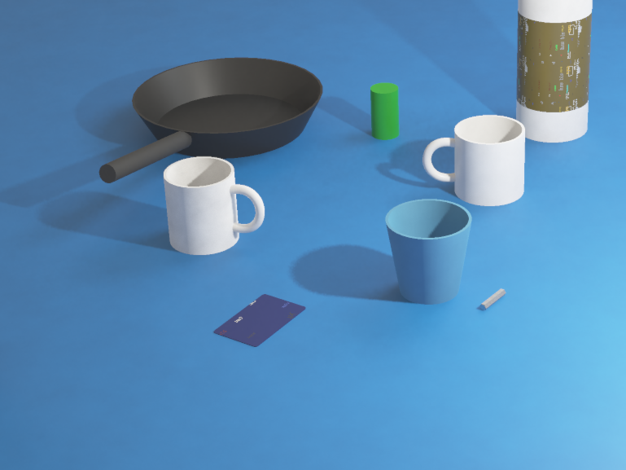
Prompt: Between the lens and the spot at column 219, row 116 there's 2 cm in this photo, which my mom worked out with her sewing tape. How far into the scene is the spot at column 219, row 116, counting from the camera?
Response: 2 cm can't be right. It looks like about 2 m.

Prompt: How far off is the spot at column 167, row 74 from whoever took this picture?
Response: 2.03 m

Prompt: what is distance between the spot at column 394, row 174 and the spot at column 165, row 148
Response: 0.27 m

